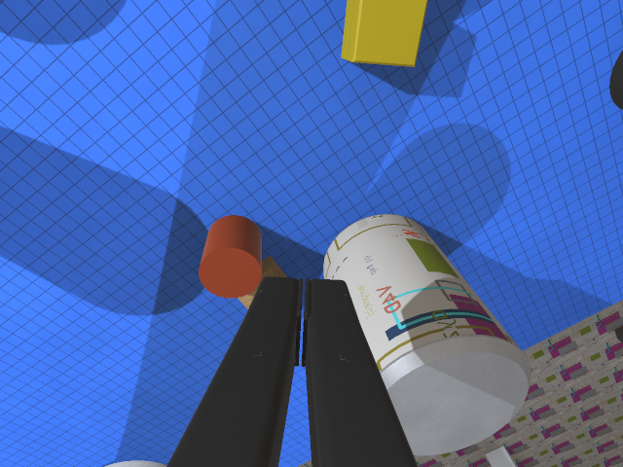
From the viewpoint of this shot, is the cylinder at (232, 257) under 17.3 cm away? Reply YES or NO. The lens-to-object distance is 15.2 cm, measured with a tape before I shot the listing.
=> YES.
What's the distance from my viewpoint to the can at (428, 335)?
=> 11.2 cm.
